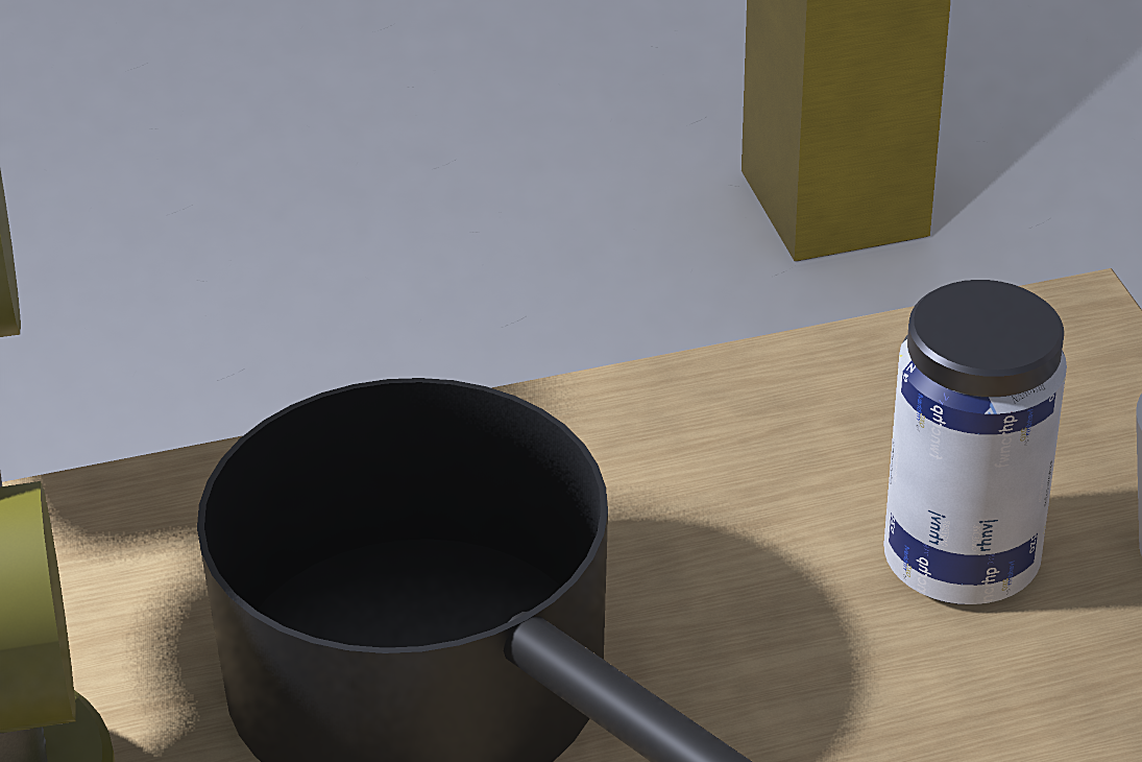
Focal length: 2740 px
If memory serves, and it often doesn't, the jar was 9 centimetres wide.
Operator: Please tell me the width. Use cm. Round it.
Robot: 7 centimetres
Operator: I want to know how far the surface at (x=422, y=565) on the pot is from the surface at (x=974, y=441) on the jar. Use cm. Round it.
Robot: 26 centimetres
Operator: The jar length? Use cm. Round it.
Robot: 15 centimetres
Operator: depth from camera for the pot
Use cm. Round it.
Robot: 124 centimetres
